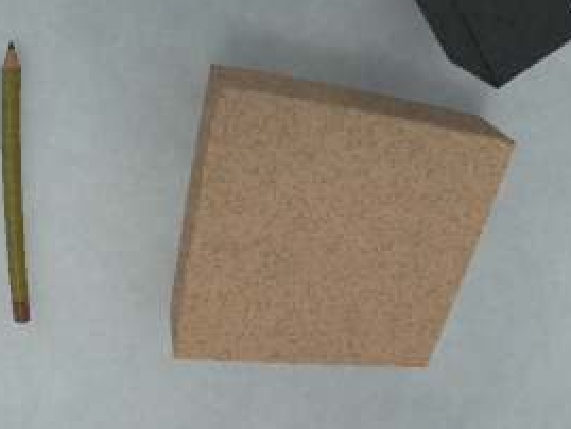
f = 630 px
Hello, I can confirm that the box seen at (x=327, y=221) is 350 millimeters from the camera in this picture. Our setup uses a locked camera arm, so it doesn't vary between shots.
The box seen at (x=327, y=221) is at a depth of 350 millimeters.
